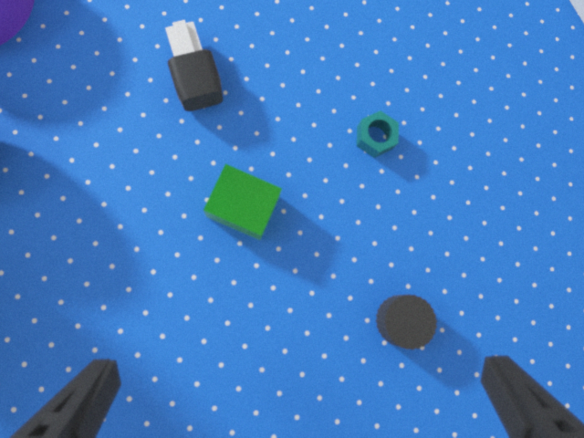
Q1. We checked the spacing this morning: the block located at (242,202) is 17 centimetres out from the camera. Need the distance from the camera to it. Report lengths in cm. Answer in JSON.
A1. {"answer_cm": 17}

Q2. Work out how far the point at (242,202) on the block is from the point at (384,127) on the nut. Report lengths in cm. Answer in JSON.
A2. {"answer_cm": 7.1}

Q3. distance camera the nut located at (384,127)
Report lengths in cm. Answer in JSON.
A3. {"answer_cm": 19.3}

